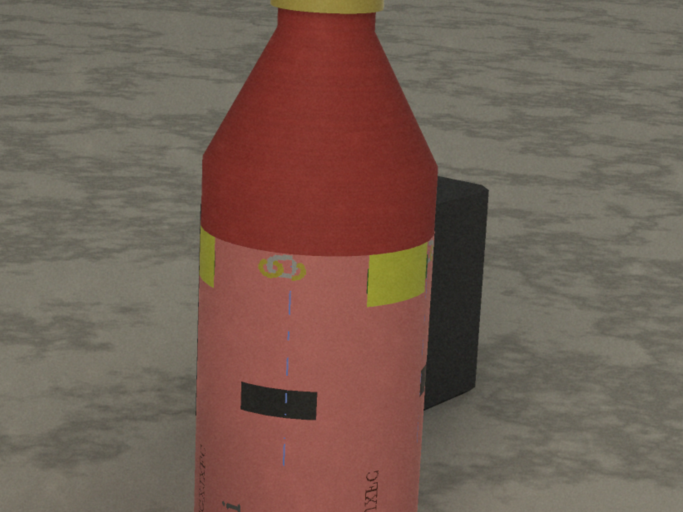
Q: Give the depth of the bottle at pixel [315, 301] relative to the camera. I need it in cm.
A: 42.6 cm
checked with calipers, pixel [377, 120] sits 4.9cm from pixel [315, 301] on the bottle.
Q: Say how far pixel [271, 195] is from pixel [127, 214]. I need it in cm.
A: 48.7 cm
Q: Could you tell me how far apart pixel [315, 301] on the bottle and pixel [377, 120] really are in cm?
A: 4.9 cm
